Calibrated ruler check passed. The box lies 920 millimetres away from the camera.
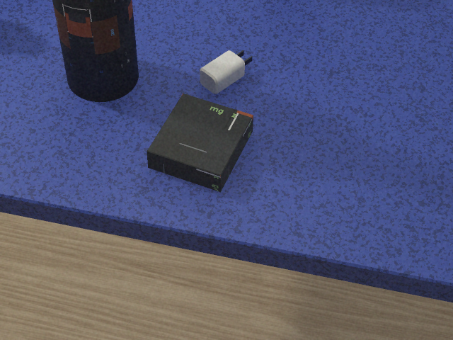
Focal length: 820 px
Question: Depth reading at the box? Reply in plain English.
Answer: Depth: 920 millimetres.

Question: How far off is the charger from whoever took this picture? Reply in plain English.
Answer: Depth: 995 millimetres.

